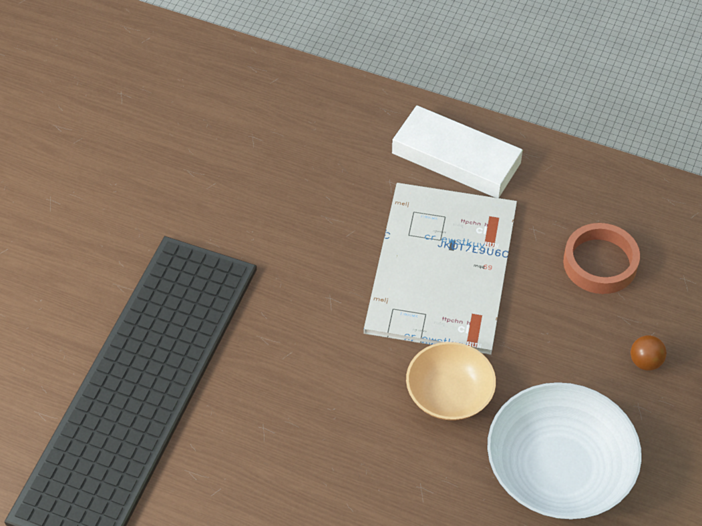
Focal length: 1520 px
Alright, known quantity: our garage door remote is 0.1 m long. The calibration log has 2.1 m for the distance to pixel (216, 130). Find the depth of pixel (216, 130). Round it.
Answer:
2.1 m
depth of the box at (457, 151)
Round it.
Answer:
2 m
